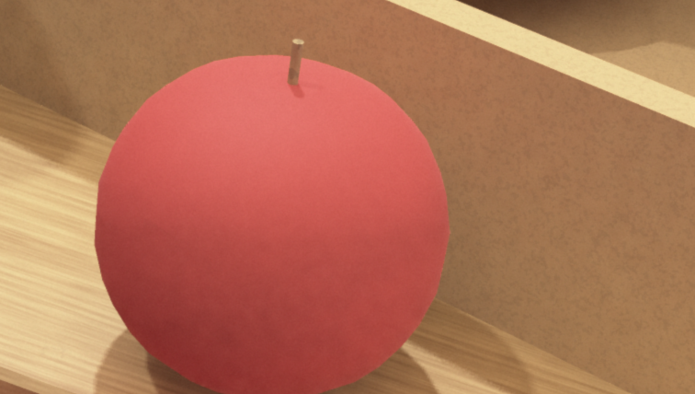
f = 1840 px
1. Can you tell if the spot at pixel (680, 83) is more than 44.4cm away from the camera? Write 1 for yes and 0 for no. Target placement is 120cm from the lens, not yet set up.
1
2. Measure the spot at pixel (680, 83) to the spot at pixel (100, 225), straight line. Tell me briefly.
approx 25.5cm
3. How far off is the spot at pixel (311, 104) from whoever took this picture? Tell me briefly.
About 40.3cm.
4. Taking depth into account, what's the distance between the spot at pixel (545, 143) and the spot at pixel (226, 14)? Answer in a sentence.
That's roughly 9.6cm.
